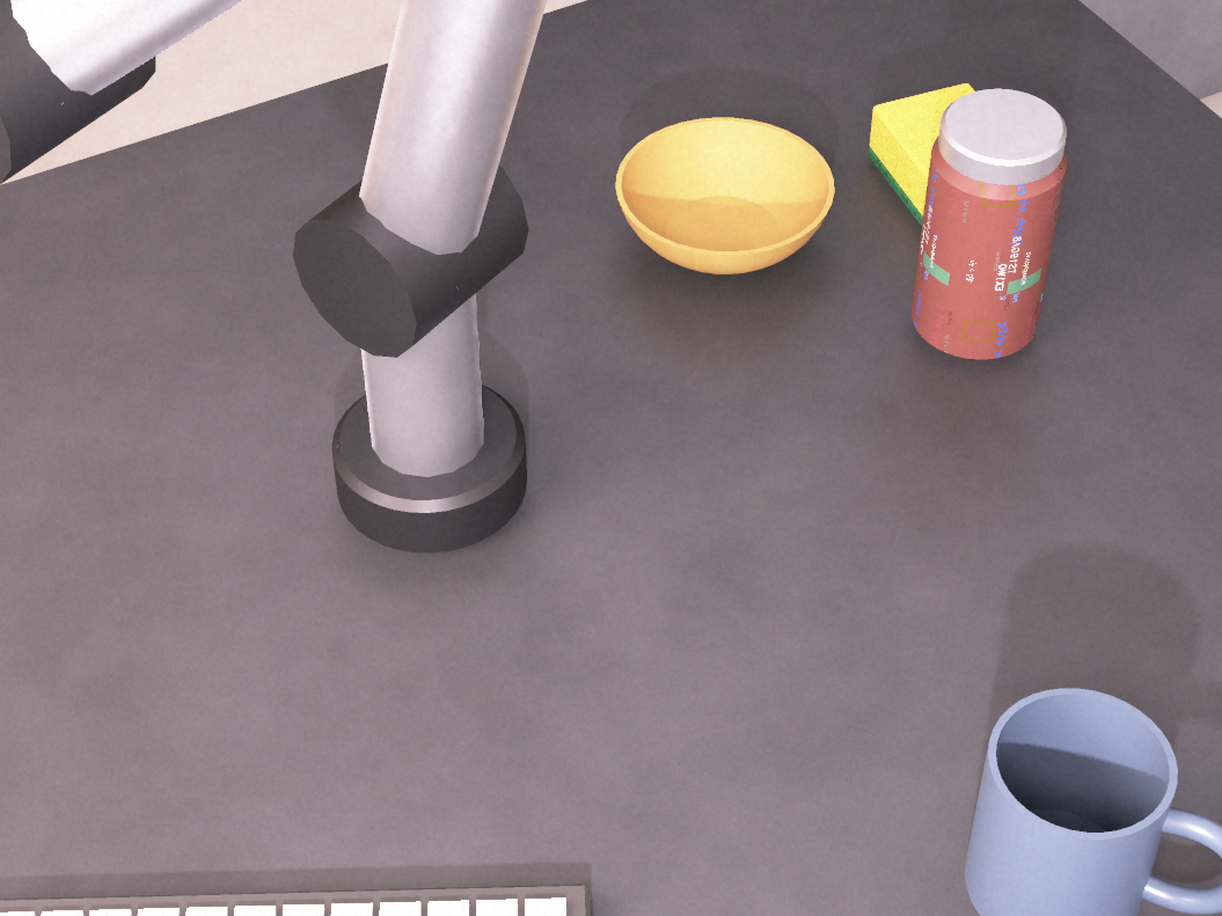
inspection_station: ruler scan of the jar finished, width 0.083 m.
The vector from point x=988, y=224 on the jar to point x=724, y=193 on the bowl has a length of 0.262 m.
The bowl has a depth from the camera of 1.614 m.
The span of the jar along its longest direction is 0.18 m.
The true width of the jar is 0.083 m.
